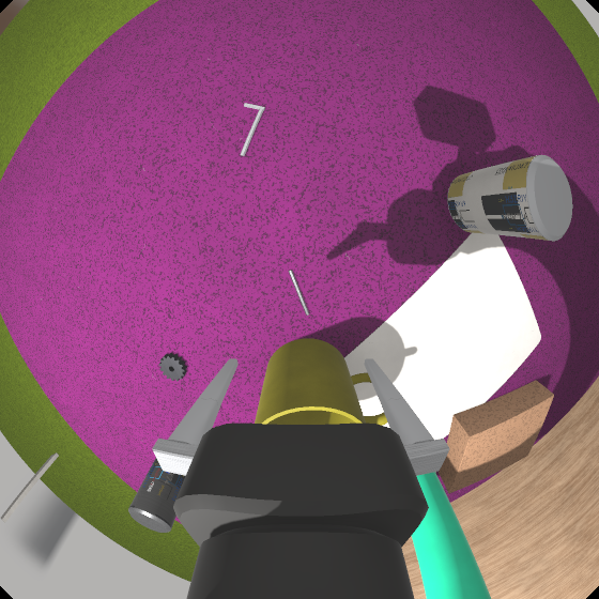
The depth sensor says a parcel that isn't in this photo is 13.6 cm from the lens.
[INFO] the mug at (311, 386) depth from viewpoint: 18.2 cm
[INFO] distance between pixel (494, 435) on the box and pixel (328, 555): 38.9 cm
